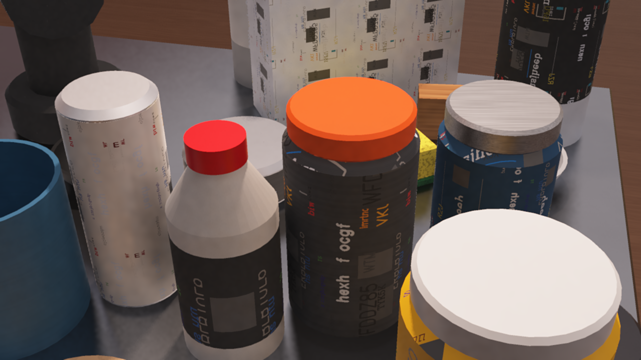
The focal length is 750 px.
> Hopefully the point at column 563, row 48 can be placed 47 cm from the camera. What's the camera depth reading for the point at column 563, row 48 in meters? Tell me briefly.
Looks like 0.544 m.
